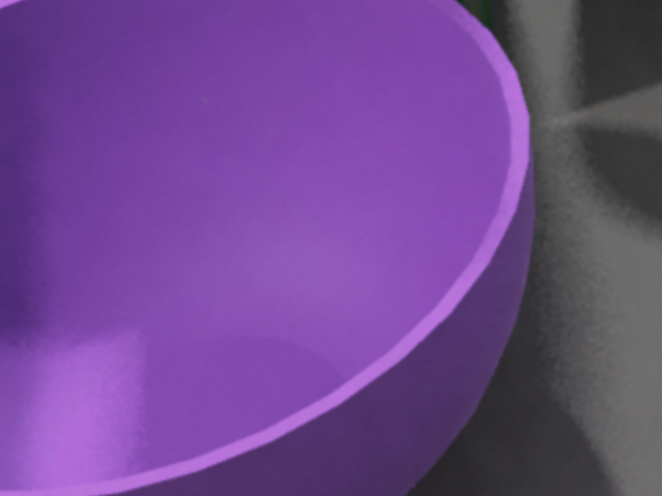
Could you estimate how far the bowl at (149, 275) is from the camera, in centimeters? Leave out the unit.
72.9

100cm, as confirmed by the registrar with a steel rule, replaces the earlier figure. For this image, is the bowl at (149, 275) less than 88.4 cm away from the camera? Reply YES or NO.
NO.

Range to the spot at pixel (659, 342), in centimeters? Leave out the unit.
95.6

